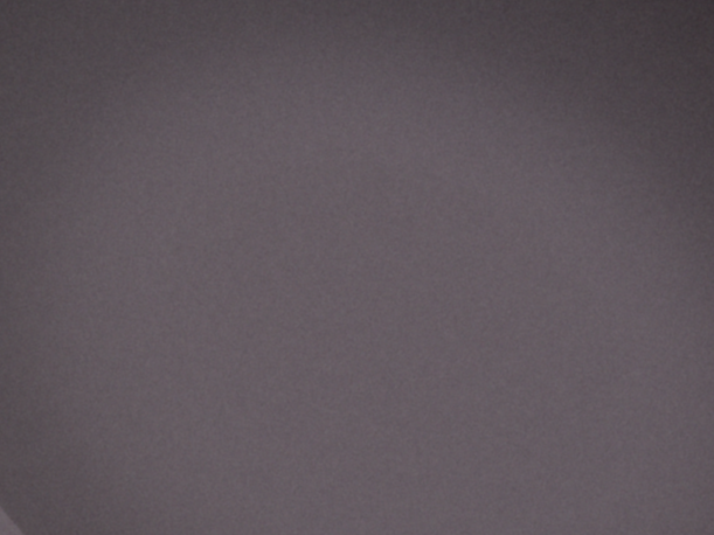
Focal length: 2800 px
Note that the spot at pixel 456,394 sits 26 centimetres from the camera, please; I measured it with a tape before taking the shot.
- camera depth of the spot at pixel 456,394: 26 centimetres.
